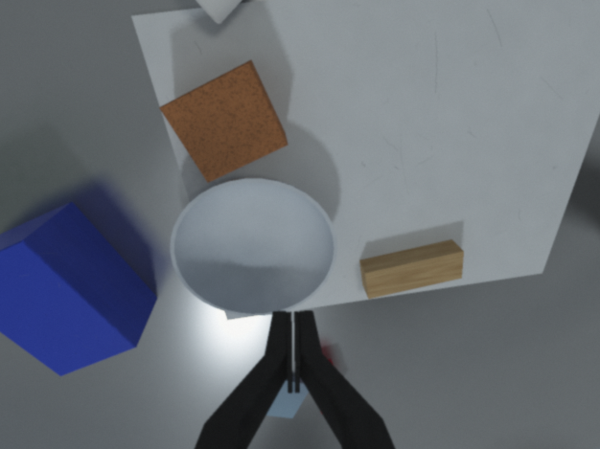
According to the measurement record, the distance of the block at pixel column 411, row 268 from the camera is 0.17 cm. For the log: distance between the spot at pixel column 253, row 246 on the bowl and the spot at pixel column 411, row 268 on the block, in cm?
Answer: Approximately 14.6 cm
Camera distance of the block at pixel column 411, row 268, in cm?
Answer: Roughly 28.6 cm. The 0.17 cm figure must have the wrong number or unit.
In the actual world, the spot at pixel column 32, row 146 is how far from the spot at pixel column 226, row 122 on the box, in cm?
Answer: Approximately 15.2 cm
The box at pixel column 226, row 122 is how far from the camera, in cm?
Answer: Approximately 19.2 cm
